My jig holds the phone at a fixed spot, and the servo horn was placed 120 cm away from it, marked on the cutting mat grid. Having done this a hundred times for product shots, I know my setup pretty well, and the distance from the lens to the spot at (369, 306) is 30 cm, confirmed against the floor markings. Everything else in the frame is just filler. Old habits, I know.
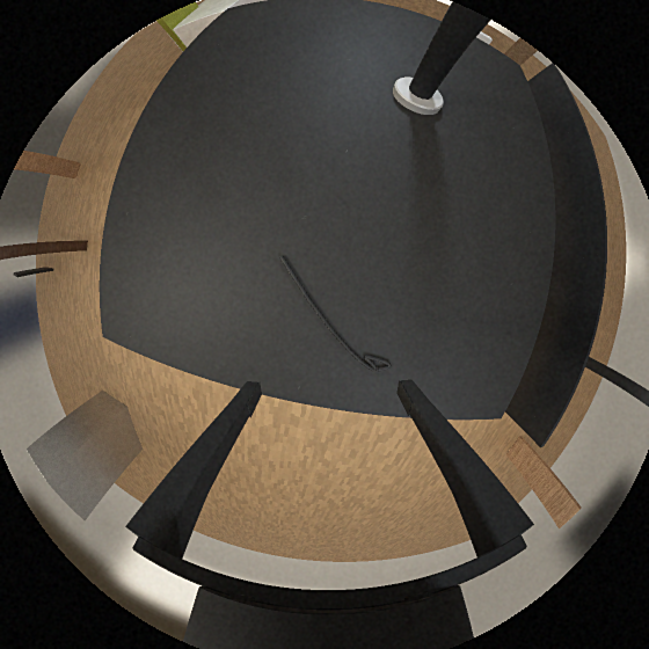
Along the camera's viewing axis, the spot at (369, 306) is 30 cm out.
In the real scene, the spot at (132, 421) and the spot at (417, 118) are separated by 267.3 cm, point to point.
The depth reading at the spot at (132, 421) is 137.3 cm.
